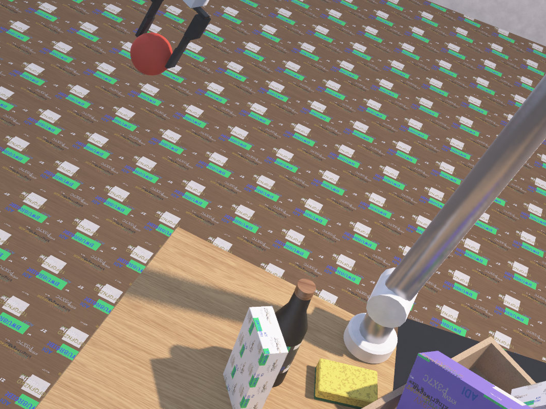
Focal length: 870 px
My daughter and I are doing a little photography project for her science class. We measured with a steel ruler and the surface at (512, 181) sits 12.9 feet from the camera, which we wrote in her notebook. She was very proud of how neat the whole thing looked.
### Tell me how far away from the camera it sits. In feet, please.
12.9 feet.

